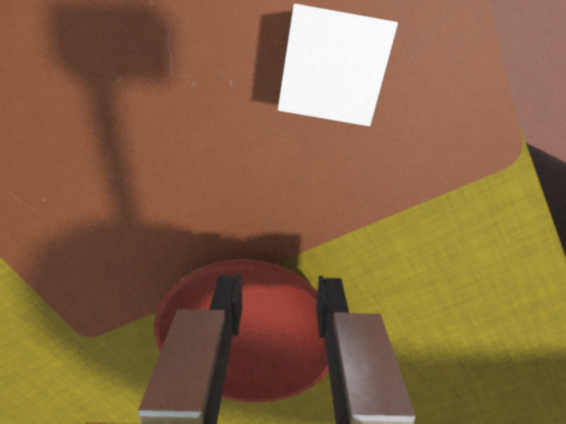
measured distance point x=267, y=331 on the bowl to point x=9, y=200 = 184 millimeters
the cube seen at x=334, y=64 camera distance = 142 millimeters
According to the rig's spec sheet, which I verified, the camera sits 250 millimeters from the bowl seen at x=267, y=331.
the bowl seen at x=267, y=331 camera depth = 250 millimeters
